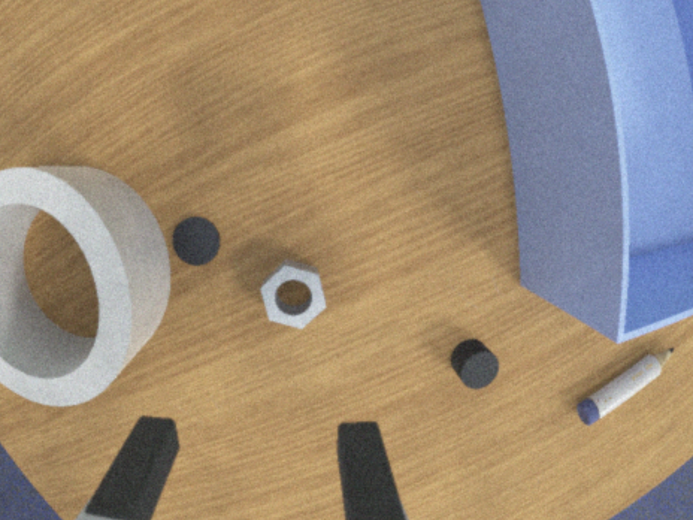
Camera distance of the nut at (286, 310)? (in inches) 7.1 inches
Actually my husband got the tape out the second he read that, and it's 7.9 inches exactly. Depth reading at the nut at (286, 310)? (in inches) 7.9 inches
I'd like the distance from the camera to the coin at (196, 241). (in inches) 7.7 inches
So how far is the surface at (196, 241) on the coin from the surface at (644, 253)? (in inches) 10.9 inches
